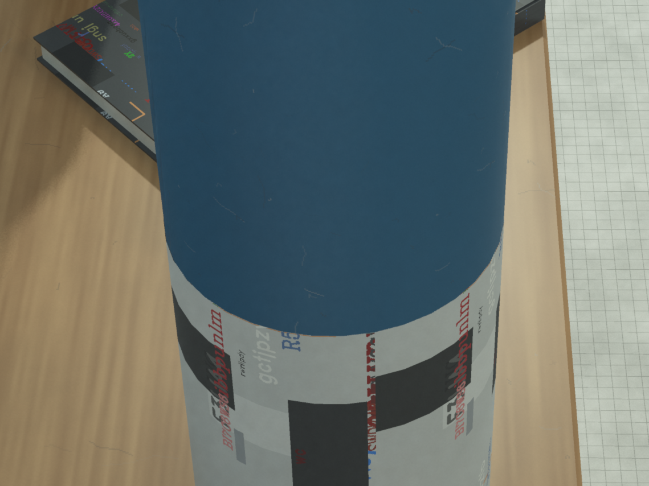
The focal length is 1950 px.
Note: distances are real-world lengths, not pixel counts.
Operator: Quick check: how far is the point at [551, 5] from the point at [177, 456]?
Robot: ~161.3 centimeters.
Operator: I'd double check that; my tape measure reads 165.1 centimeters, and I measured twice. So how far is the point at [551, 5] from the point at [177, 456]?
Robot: 165.1 centimeters.
